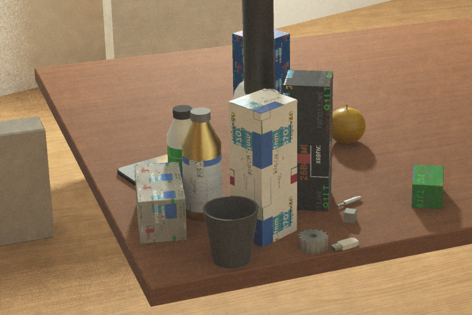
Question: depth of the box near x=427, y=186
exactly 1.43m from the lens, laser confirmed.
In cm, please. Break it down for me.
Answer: Depth = 143.0 cm (as stated)
So the depth is 143.0 cm.
